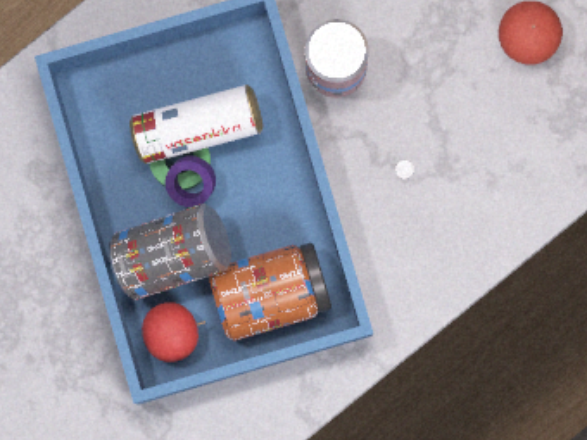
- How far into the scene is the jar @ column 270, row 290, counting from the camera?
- 2.54 meters
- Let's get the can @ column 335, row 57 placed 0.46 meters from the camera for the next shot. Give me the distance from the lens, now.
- 2.53 meters
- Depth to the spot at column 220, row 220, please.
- 2.57 meters
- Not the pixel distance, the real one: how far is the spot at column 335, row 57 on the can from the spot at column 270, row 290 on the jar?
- 0.25 meters
